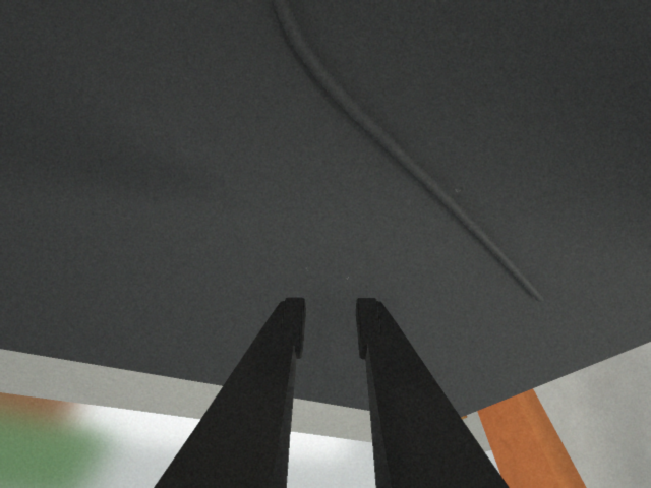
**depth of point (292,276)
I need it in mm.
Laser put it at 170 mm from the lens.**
The camera is 170 mm from point (292,276).

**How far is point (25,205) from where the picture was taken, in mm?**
138 mm from the camera.

